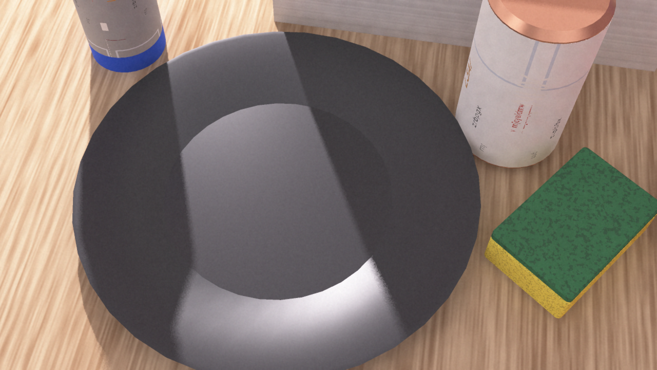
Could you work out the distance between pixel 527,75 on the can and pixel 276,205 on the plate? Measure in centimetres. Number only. 16.2
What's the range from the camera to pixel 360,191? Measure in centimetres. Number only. 48.4
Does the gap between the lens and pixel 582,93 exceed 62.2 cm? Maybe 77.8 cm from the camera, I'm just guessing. no
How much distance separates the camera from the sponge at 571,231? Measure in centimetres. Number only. 44.2
